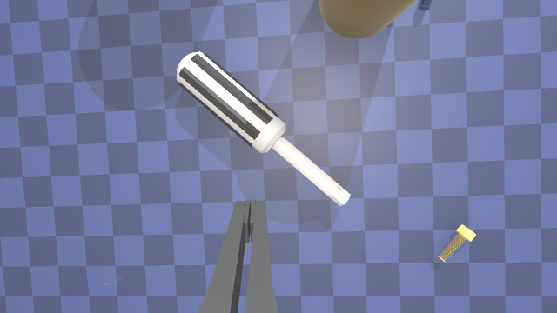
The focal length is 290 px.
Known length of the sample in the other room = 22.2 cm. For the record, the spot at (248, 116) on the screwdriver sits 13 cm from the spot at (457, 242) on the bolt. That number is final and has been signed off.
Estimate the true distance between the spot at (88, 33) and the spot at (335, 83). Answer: The vector from the spot at (88, 33) to the spot at (335, 83) has a length of 14.9 cm.
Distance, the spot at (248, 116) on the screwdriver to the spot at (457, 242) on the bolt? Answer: A string stretched from the spot at (248, 116) on the screwdriver to the spot at (457, 242) on the bolt would measure 13 cm.
